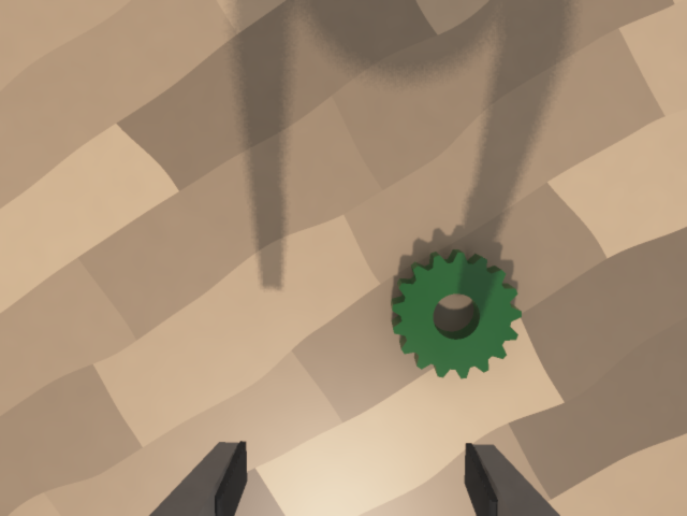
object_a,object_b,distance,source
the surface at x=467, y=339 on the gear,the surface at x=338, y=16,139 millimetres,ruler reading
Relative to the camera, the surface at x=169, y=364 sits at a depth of 242 millimetres.
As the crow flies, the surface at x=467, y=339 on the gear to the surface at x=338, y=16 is 139 millimetres.
